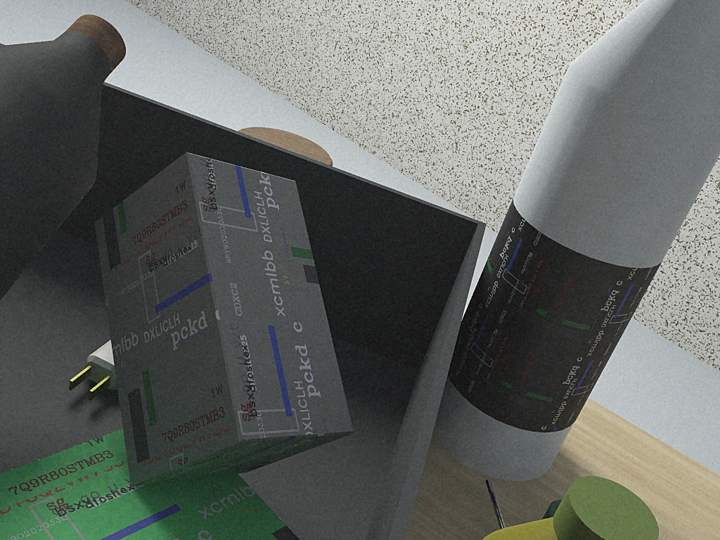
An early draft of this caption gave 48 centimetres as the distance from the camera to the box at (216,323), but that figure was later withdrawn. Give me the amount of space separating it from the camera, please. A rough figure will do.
31 centimetres
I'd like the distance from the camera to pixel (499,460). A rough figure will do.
48 centimetres
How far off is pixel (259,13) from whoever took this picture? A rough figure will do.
370 centimetres
